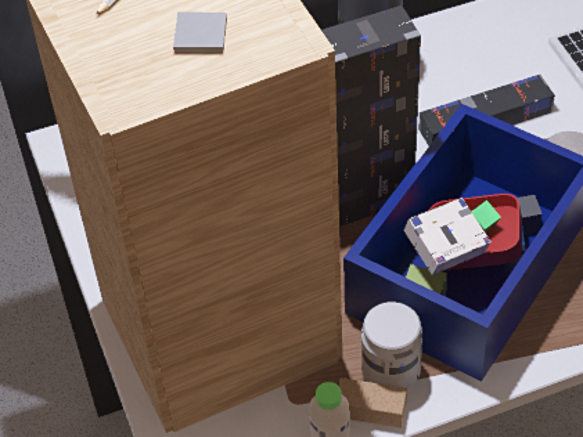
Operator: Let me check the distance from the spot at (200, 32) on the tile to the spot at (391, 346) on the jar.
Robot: 0.49 m
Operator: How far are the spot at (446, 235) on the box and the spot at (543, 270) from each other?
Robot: 0.14 m
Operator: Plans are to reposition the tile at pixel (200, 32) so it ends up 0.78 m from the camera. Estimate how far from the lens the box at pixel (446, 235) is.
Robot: 1.79 m
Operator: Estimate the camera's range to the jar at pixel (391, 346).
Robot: 1.71 m
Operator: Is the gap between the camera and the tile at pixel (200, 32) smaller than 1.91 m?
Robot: yep
